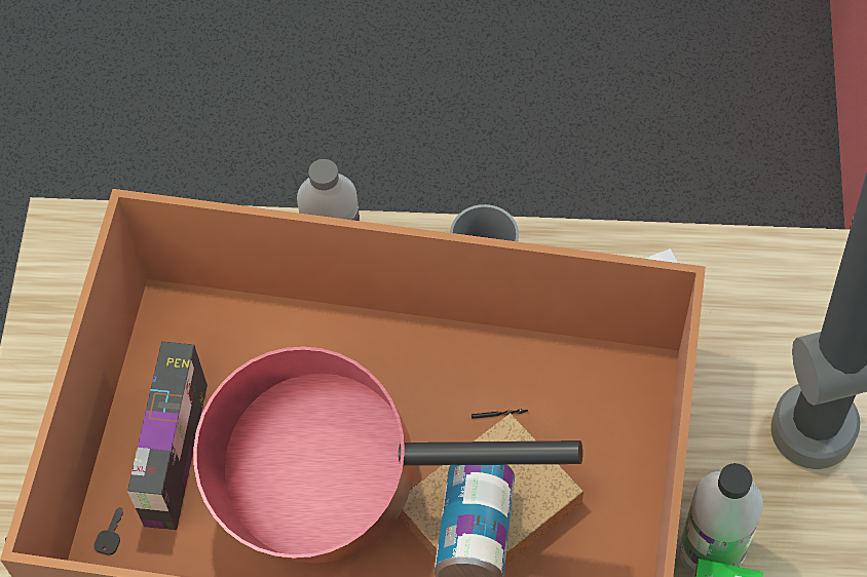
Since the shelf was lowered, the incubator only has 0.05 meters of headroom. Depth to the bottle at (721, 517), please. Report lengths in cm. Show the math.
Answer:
Actual span ≈ 6.3 cm
Edge pixels: (688, 511), (754, 530)
Apparent span = √((754 − 688)² + (530 − 511)²) = 69 px
Focal length ≈ 1710 px
Depth = focal length × actual span / apparent span = 1710 × 6.3 / 69 = 156.1 cm
